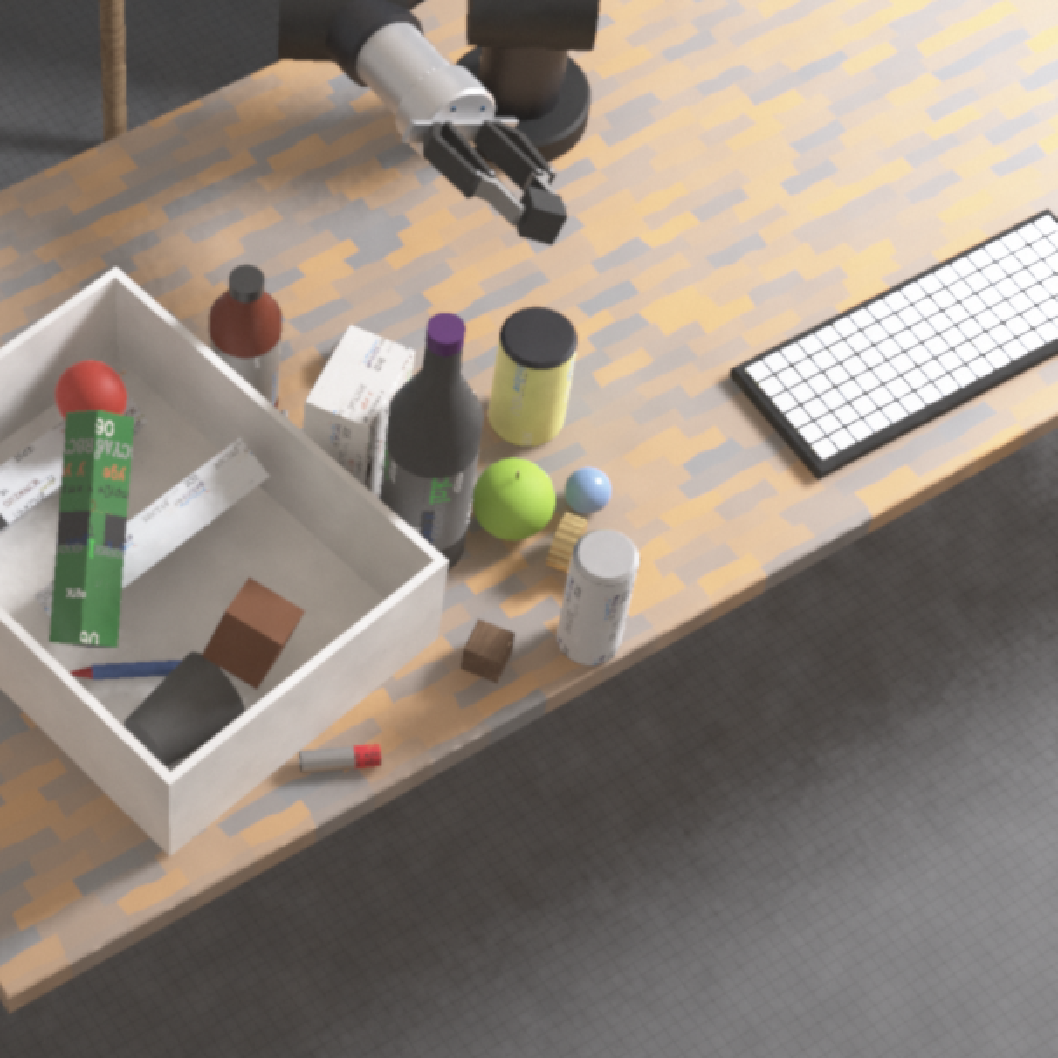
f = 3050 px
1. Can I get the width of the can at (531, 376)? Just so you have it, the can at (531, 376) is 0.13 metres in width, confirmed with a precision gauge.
0.13 metres
